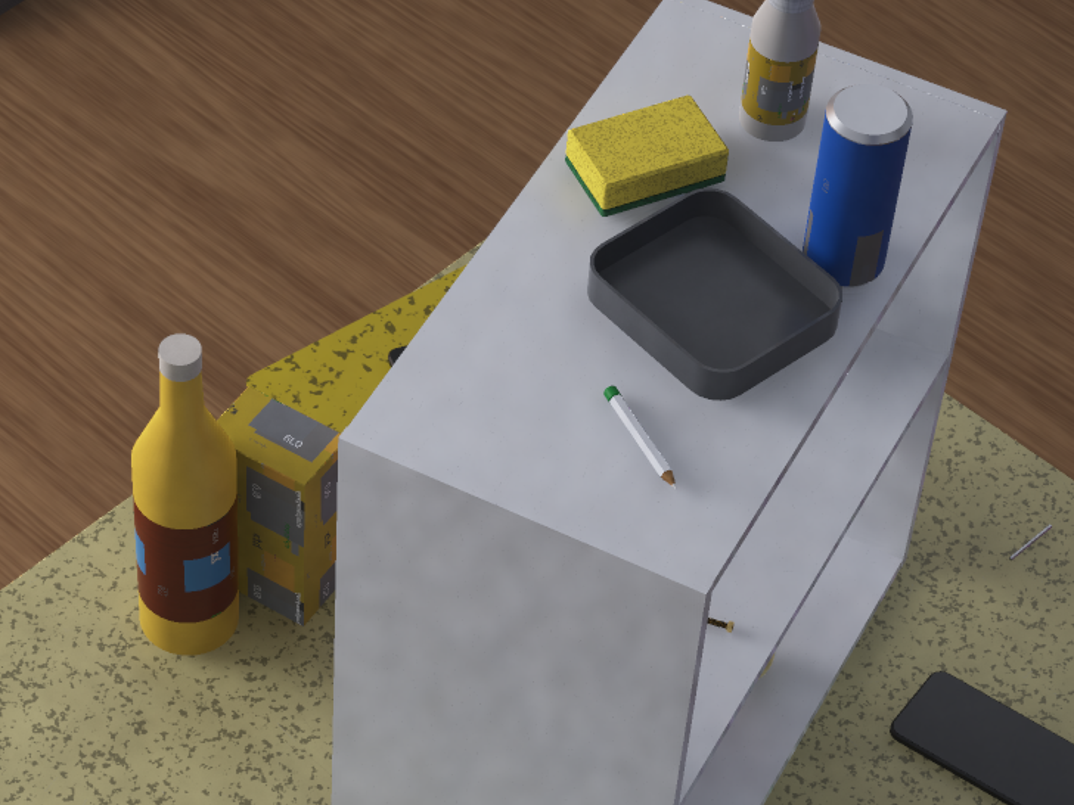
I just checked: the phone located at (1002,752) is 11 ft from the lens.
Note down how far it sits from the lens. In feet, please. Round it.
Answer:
11 ft
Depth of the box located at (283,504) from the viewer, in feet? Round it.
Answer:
~11 ft
